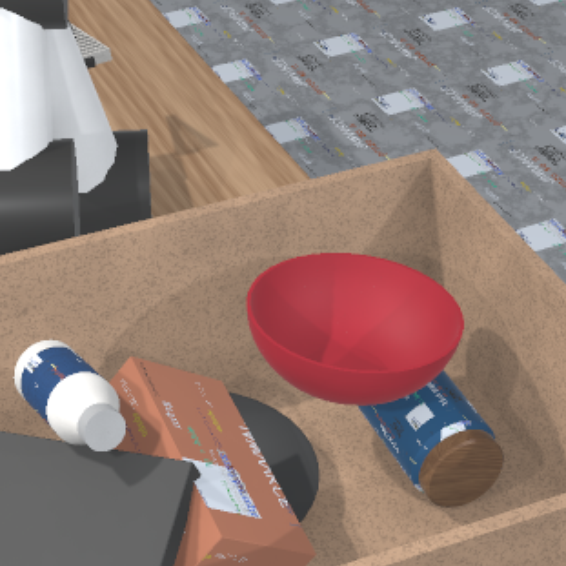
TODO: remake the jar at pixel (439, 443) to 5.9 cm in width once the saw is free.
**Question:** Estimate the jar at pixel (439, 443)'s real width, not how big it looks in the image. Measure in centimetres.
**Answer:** 6.9cm

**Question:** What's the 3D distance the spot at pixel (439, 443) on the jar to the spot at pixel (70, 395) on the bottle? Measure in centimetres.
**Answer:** 29.2cm

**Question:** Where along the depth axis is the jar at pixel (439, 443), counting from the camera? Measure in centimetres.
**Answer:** 128.3cm

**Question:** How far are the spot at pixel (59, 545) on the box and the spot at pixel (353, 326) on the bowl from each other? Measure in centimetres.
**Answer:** 33.5cm

